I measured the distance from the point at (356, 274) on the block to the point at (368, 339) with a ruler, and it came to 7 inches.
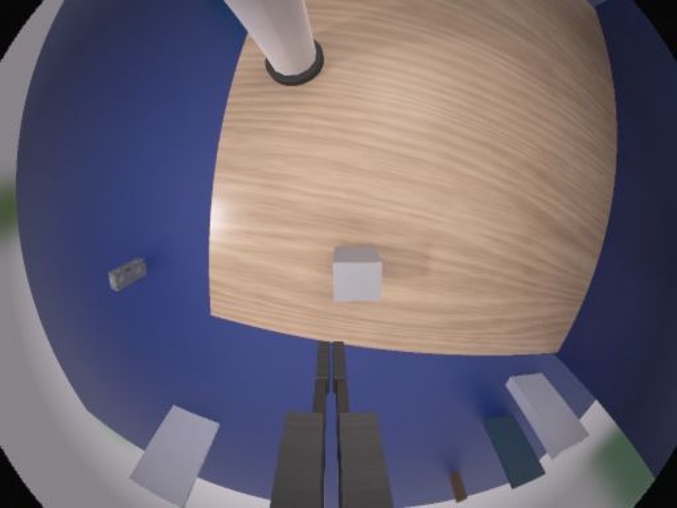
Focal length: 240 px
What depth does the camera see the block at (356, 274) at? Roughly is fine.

It's 12 inches away.

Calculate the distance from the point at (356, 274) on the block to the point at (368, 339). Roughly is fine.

It comes to 7 inches.

